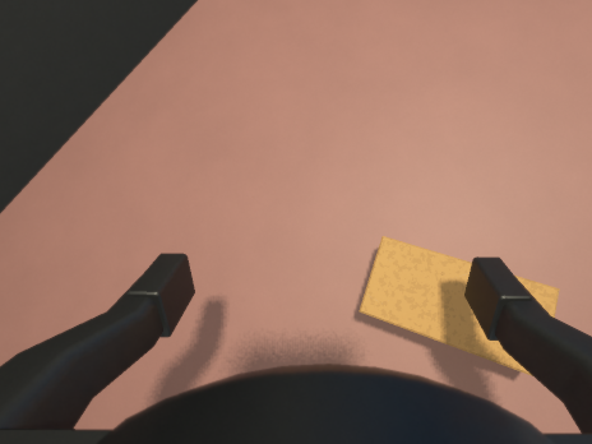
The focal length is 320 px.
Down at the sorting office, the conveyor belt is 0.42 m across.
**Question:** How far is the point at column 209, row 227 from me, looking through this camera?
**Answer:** Approximately 0.204 m.

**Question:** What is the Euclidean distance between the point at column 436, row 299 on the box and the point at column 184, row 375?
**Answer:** Approximately 0.138 m.

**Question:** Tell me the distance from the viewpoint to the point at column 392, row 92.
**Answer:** Approximately 0.188 m.

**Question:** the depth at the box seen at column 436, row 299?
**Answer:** Approximately 0.135 m.

